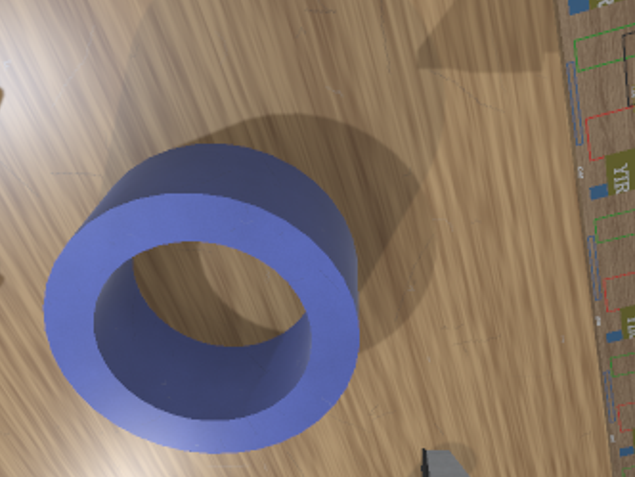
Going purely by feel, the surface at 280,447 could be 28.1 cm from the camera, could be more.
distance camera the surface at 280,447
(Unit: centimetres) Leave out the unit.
32.2
